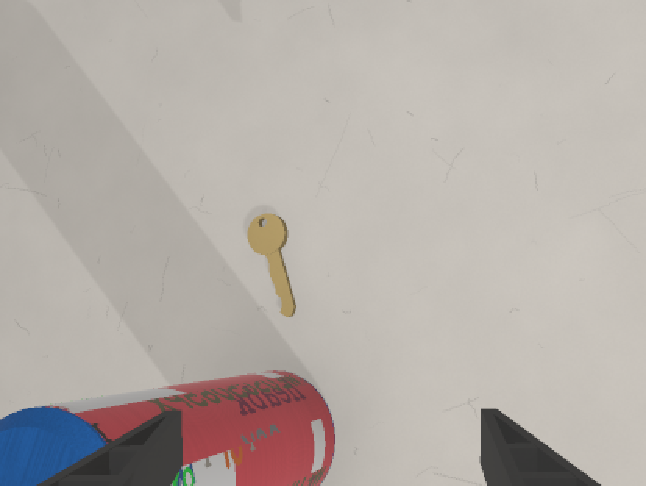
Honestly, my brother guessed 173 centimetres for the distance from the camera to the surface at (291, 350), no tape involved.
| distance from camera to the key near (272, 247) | 30 centimetres |
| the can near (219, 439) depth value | 21 centimetres |
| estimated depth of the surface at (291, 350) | 30 centimetres |
